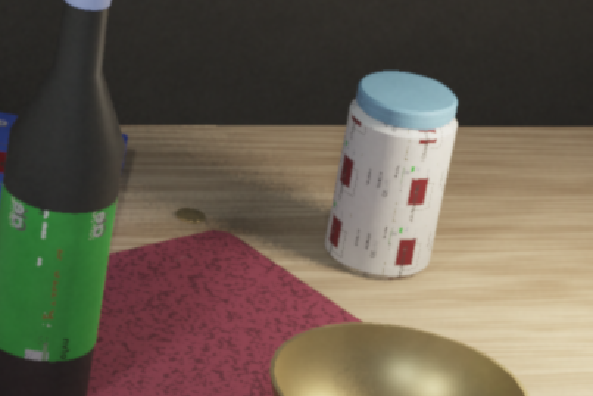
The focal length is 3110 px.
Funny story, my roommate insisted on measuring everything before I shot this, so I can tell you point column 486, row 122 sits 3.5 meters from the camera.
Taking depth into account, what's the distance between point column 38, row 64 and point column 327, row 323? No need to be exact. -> ~0.6 meters
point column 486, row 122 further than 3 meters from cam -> yep
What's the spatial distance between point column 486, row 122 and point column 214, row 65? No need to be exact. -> ~0.3 meters
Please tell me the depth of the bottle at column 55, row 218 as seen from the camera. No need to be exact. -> ~2.6 meters
